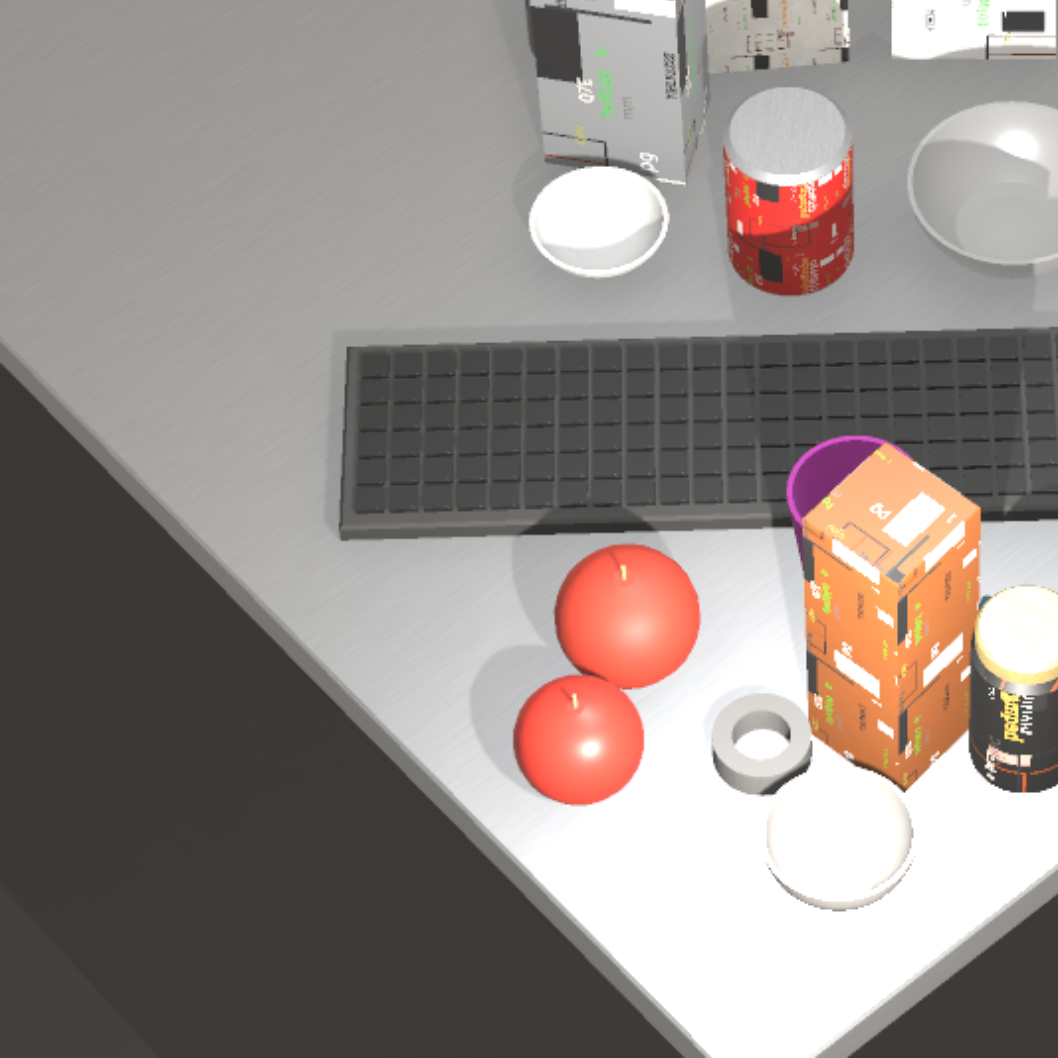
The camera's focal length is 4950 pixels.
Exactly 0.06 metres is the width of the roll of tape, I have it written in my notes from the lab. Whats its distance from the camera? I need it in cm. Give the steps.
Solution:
Physical size ≈ 6.0 cm (as stated)
Edge pixels: (712, 744), (811, 744)
Apparent size = 811 - 712 = 99 px
Depth = focal length * physical size / apparent size = 4950 * 6.0 / 99 = 300.0 cm
